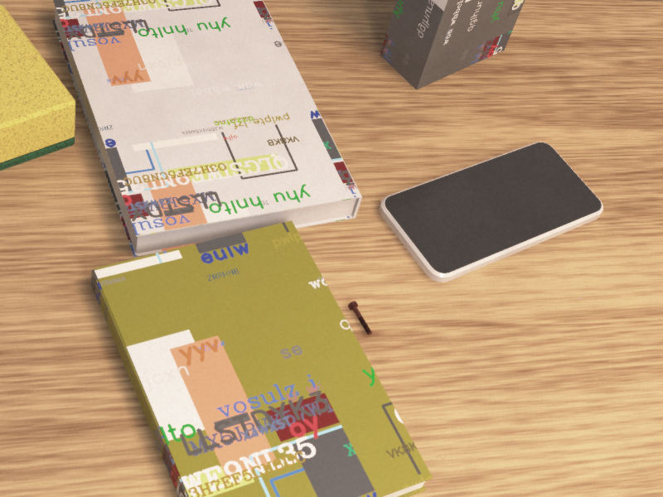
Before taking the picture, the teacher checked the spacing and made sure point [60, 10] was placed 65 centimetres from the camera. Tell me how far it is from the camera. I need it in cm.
65 centimetres
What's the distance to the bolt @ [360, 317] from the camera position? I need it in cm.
57 centimetres
